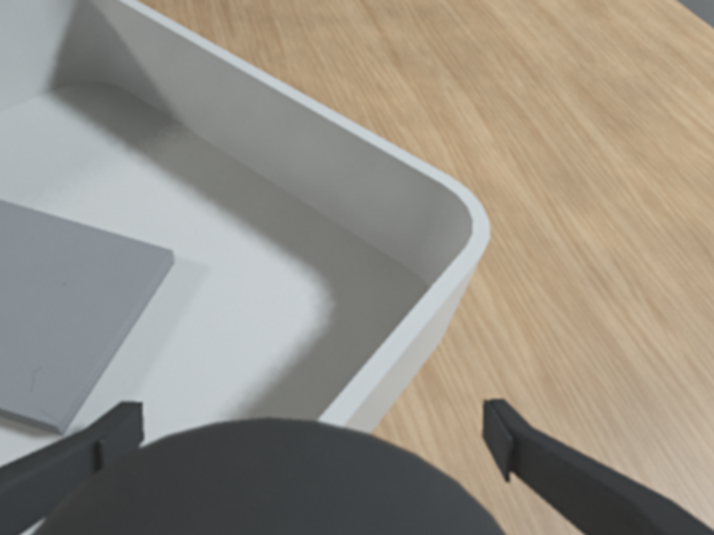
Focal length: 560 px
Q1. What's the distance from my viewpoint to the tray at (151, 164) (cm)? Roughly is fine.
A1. 24 cm

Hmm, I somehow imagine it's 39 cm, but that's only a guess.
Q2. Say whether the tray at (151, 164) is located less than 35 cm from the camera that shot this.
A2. yes

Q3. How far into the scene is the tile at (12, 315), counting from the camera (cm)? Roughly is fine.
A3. 17 cm

